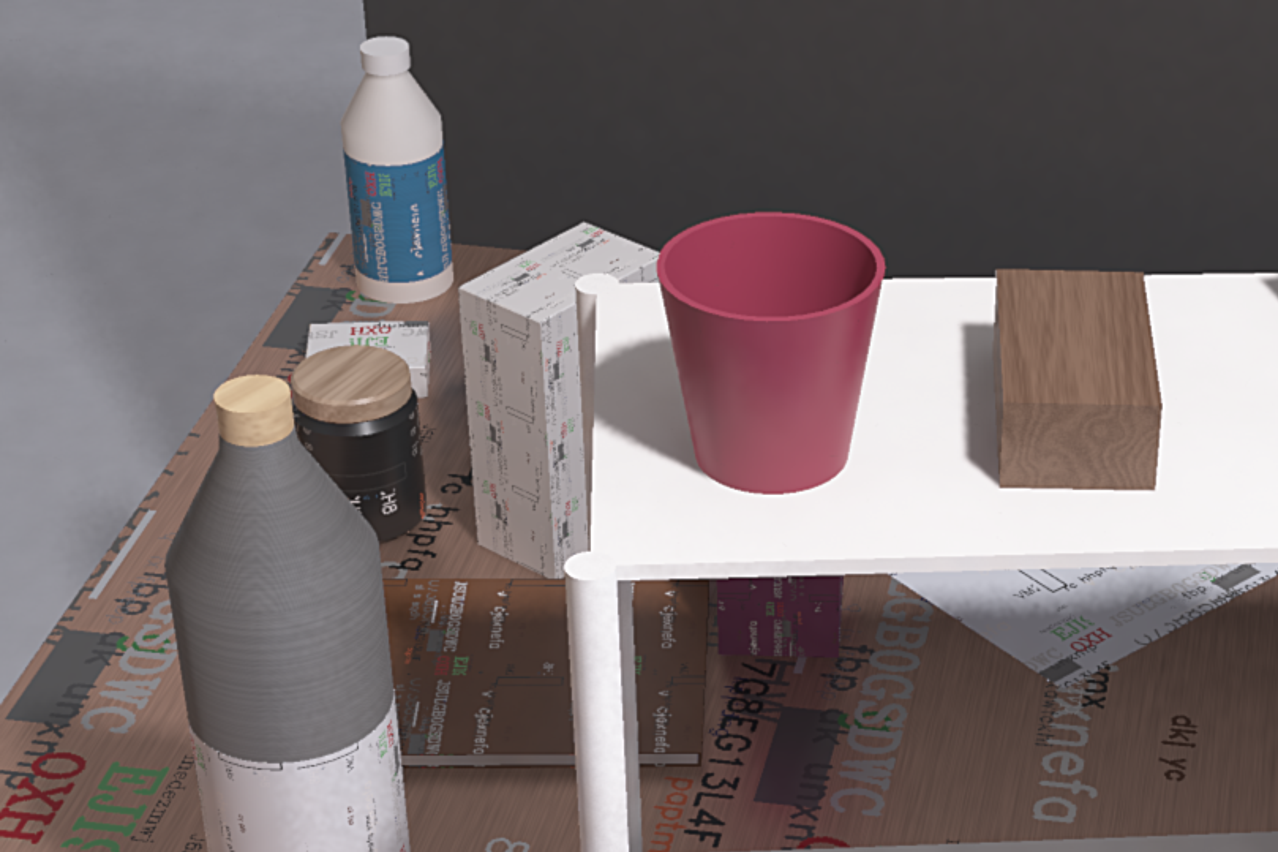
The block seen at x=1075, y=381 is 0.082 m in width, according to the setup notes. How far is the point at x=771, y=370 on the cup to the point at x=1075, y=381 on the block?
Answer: Roughly 0.157 m.
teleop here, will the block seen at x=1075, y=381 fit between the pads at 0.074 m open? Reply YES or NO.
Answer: NO.
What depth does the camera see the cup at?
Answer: Roughly 1.35 m.
